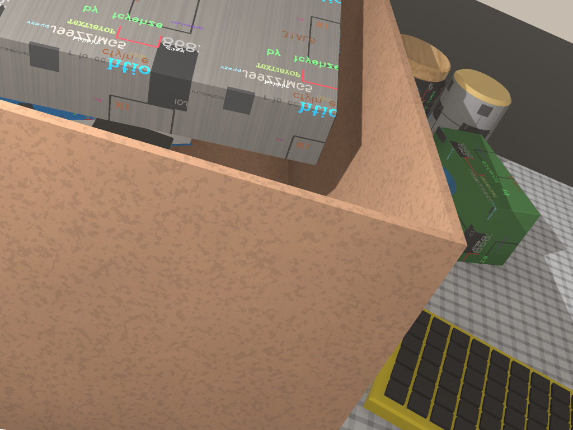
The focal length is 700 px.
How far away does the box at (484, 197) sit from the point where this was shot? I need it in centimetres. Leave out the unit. 68
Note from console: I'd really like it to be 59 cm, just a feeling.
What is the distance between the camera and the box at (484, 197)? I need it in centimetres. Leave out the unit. 68
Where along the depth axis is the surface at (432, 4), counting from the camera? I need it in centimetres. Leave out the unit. 456
